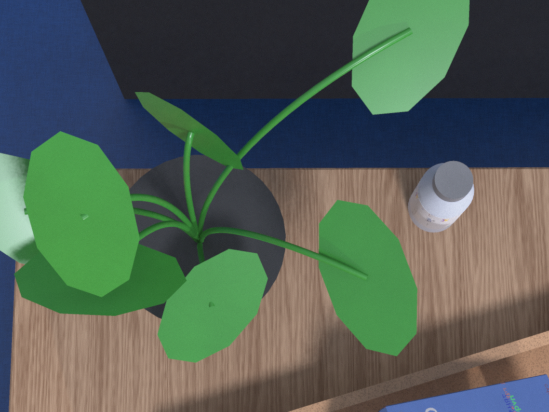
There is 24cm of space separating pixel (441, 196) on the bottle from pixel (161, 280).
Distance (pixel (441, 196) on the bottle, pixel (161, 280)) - 24cm
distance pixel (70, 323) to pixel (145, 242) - 12cm
